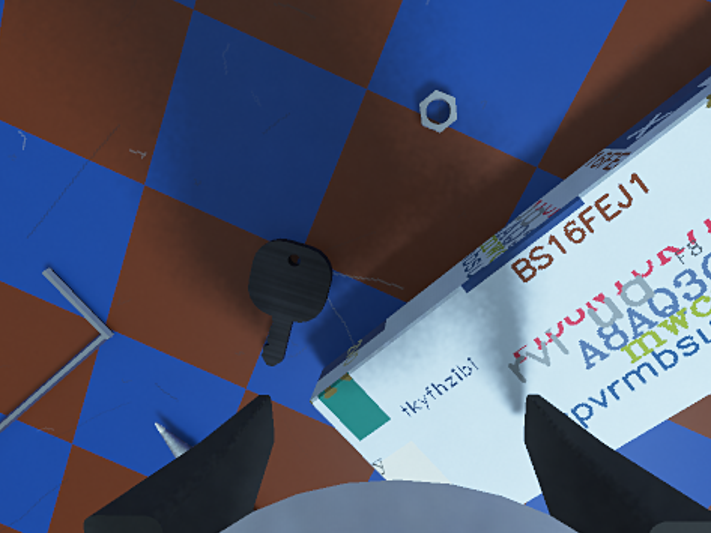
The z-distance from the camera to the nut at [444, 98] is 12 centimeters.
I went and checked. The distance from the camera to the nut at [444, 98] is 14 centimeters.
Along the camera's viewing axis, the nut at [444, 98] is 14 centimeters out.
